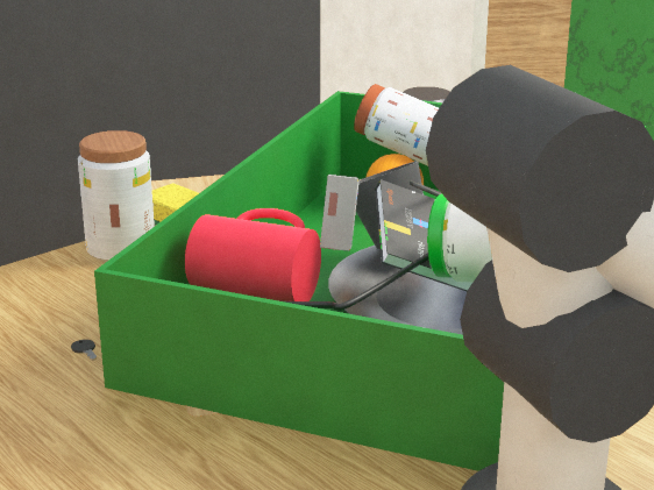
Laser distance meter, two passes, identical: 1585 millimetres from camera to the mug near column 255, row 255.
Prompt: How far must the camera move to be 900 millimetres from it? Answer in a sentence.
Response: That comes to 685 millimetres.

